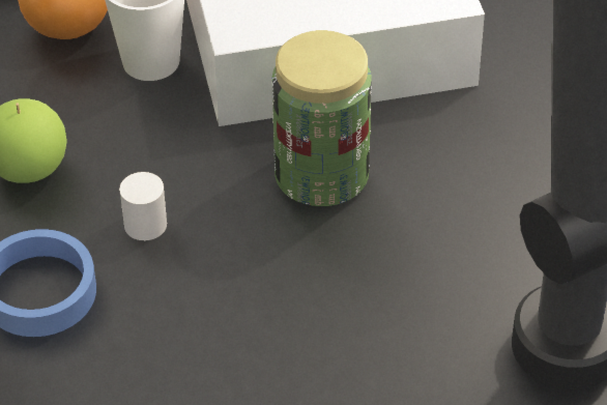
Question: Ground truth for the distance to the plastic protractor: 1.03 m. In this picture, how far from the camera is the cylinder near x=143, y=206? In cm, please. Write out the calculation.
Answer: True span ≈ 3.4 cm
Edge pixels: (122, 208), (165, 204)
Span in the image = √((165 − 122)² + (208 − 204)²) = 43 px
Focal length ≈ 1800 px
Depth = focal length × true span / span in the image = 1800 × 3.4 / 43 = 142.3 cm
